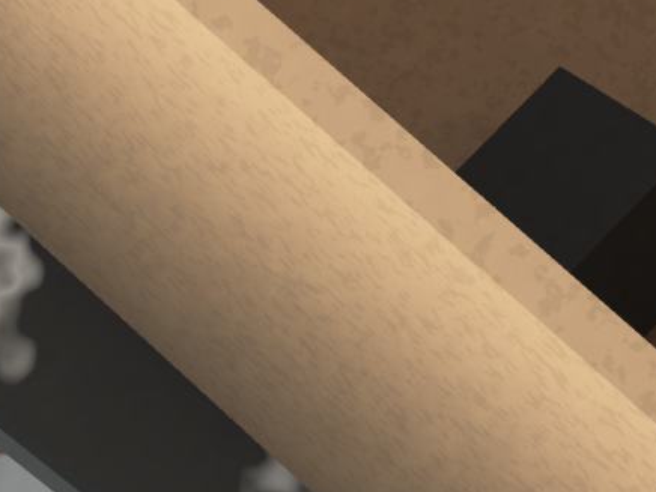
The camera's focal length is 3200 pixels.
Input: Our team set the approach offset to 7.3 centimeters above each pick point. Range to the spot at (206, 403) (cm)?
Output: 62.2 cm
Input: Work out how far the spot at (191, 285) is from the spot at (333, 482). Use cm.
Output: 6.1 cm
